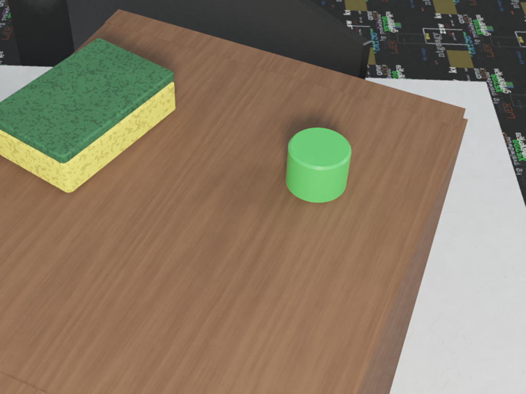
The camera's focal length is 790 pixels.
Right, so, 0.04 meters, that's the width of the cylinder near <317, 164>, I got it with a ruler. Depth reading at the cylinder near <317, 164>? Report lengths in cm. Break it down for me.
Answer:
Actual size = 4.0 cm (given)
Edges: (287, 161), (348, 168)
Size in the image = √((348 - 287)² + (168 - 161)²) = 61 px
Depth = focal length · actual size / size in the image = 790 · 4.0 / 61 = 51.8 cm
